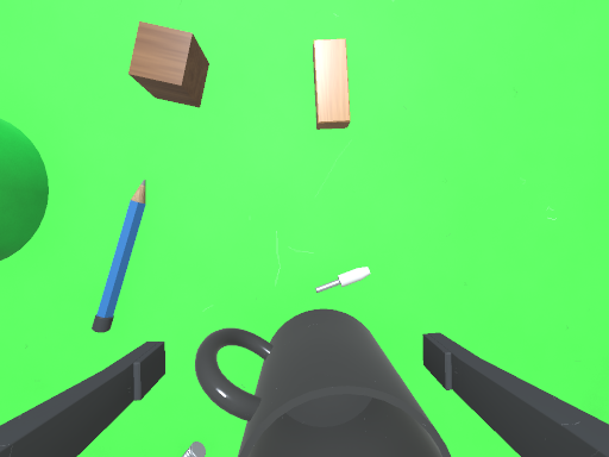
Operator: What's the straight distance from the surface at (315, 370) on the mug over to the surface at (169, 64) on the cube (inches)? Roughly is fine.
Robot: 7 inches
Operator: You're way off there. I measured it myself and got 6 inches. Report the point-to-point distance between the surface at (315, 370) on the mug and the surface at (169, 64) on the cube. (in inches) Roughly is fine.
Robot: 6 inches
